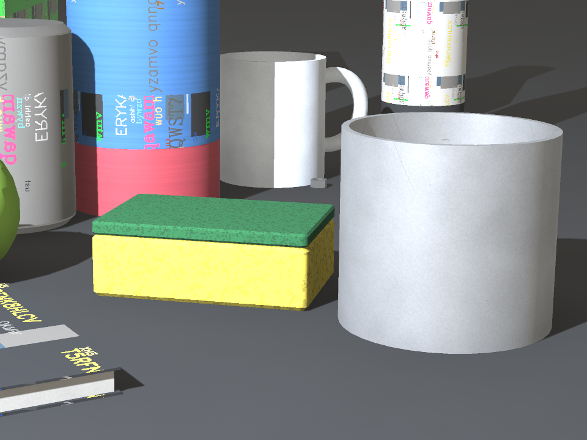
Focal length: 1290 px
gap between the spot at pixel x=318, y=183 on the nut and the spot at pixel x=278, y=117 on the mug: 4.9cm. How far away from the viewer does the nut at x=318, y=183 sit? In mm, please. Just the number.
814
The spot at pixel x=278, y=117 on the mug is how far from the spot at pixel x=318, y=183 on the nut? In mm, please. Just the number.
49
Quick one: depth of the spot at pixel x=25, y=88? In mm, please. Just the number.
669
